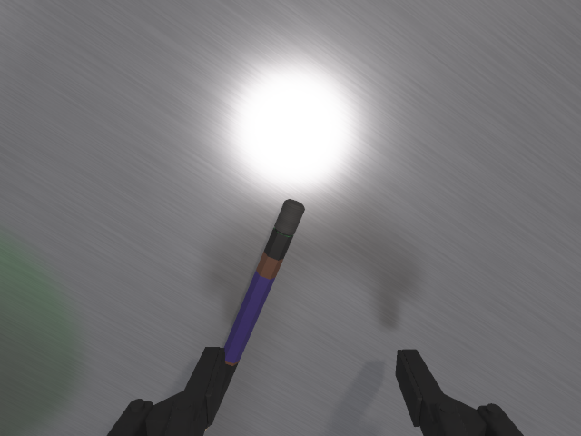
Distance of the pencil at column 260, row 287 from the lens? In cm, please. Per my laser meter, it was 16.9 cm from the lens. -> The camera is 16.9 cm from the pencil at column 260, row 287.
